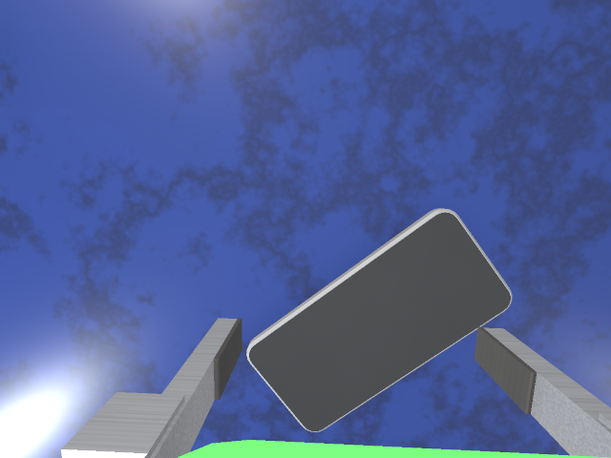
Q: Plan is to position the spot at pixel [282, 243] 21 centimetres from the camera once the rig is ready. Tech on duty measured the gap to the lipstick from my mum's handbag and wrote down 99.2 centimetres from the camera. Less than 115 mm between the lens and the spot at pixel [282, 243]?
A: no
